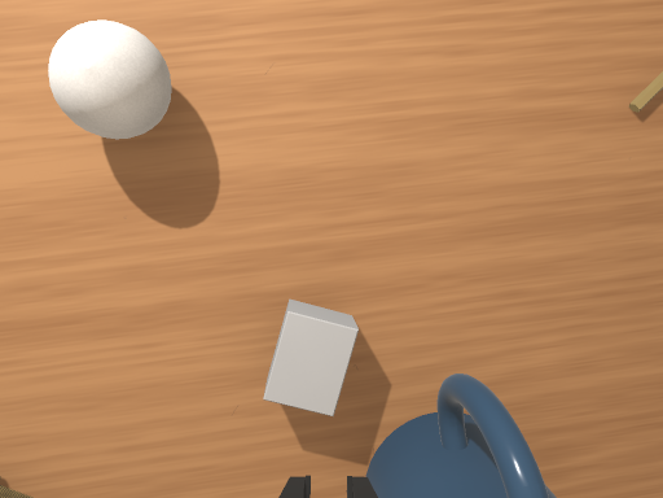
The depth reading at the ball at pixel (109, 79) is 15 centimetres.
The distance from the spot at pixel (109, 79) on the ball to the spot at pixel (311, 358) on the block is 12 centimetres.
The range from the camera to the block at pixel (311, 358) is 18 centimetres.
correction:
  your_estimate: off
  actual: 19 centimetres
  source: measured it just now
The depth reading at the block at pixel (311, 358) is 19 centimetres.
